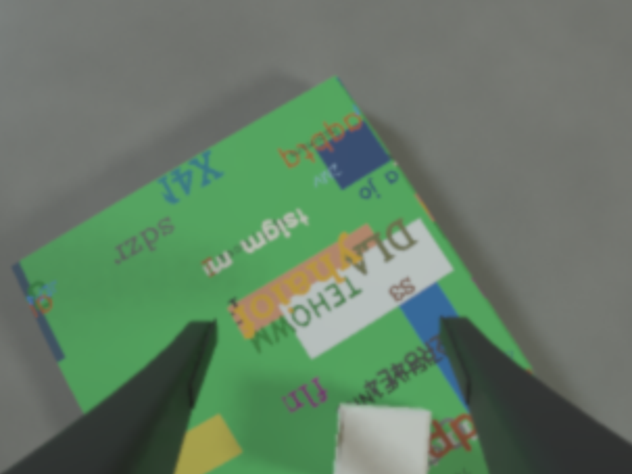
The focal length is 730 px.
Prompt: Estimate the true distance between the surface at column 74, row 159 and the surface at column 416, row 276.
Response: Approximately 122 millimetres.

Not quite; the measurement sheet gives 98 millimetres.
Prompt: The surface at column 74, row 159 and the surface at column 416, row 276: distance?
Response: 98 millimetres.

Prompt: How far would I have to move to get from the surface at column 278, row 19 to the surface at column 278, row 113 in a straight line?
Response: Approximately 37 millimetres.

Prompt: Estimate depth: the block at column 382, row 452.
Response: Approximately 147 millimetres.

